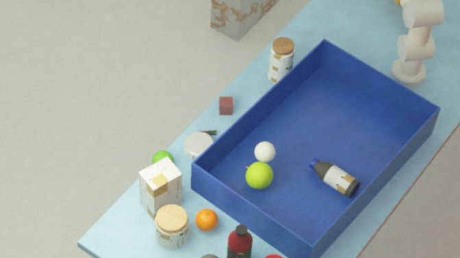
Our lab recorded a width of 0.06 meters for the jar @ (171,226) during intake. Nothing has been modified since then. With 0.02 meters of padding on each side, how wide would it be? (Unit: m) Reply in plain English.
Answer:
It works out to 0.1 meters.
